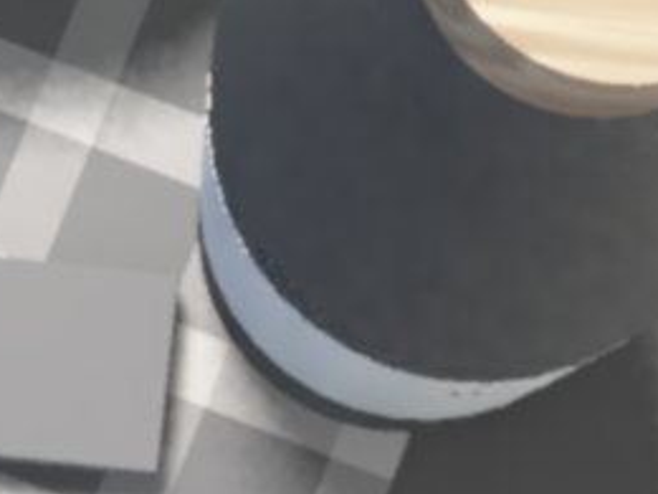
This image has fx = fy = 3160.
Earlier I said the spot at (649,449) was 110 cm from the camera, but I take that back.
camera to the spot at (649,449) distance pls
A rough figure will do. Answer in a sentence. The scene depth at the spot at (649,449) is 47 cm.
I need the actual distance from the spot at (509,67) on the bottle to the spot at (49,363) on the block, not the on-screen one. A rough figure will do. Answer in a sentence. The direct distance between the spot at (509,67) on the bottle and the spot at (49,363) on the block works out to 21 cm.
